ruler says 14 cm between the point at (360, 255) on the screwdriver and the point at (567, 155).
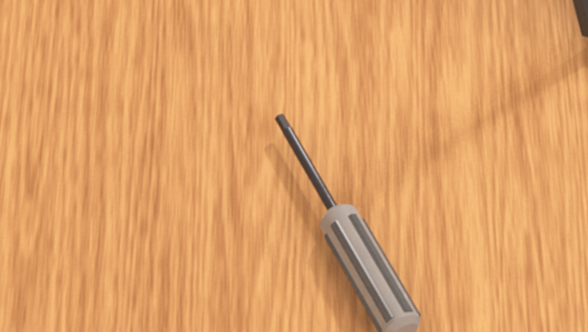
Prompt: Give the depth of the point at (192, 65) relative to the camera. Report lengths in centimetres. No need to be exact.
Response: 118

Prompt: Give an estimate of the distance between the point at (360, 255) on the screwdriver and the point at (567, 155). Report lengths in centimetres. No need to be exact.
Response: 14

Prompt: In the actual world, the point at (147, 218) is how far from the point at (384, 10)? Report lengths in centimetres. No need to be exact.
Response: 19

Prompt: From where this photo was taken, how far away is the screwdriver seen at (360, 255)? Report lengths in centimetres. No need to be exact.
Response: 109

